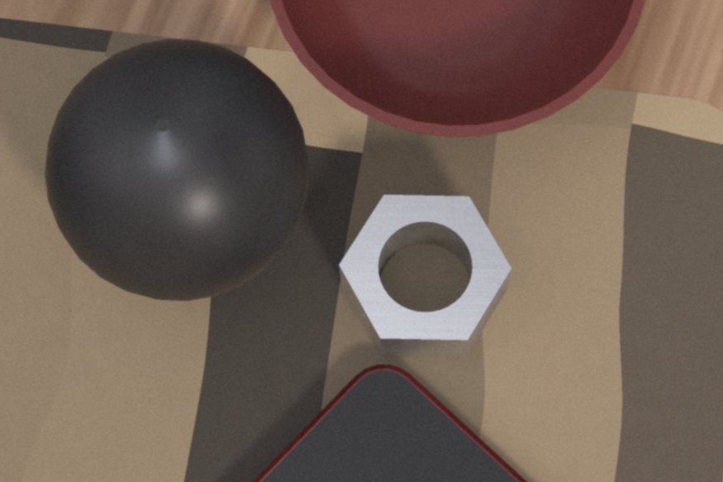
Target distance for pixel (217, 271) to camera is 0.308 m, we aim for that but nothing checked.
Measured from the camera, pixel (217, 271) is 0.486 m away.
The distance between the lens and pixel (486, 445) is 0.508 m.
